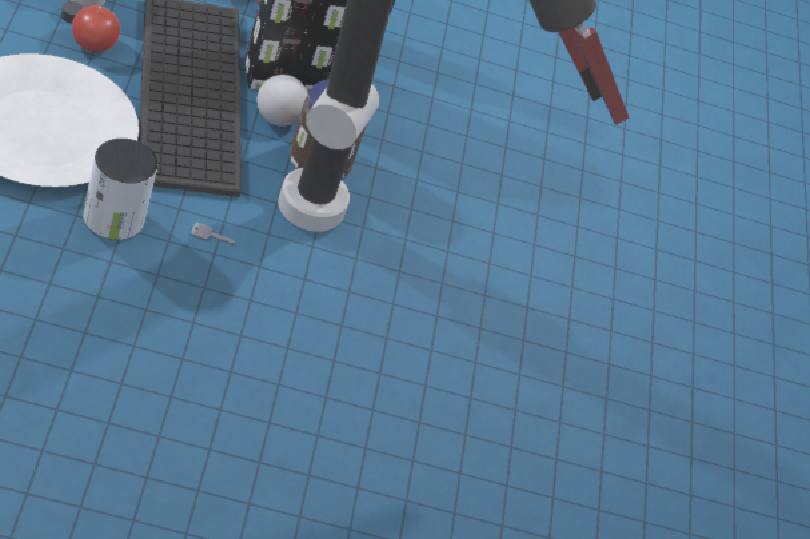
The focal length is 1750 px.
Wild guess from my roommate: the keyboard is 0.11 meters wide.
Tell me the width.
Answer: 0.13 meters.
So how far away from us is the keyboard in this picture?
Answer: 2.33 meters.
